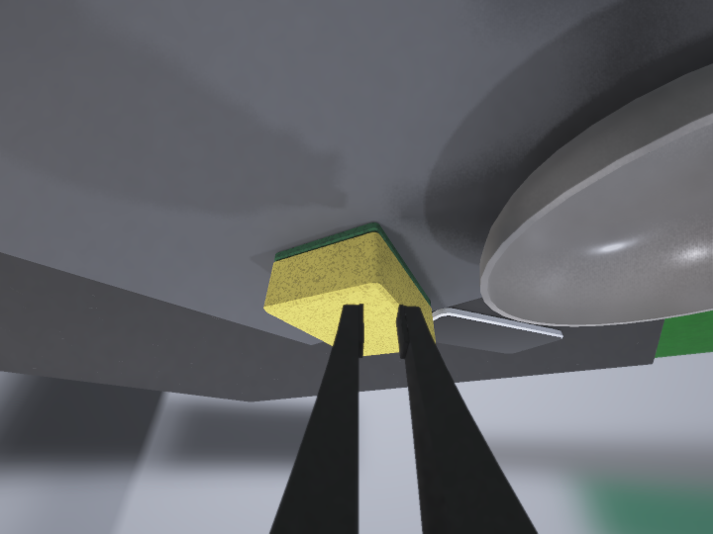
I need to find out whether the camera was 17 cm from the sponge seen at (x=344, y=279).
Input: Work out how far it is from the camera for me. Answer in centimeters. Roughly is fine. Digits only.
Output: 14
